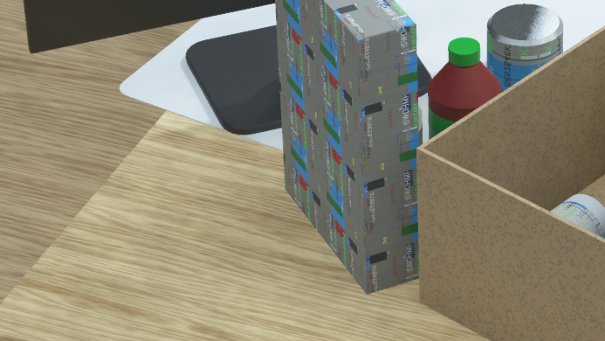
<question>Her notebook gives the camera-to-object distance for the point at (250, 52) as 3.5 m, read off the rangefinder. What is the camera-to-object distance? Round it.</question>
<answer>You said it's 3.5 m.</answer>
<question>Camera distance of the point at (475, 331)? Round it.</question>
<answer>3.1 m.</answer>
